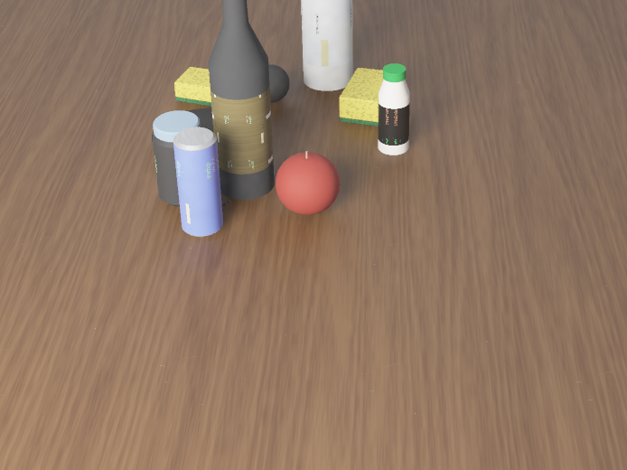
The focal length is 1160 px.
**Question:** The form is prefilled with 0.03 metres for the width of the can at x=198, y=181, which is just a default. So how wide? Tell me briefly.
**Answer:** Somewhere near 0.05 metres.

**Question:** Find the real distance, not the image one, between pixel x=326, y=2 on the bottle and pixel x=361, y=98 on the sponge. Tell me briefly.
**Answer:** 0.15 metres or so.

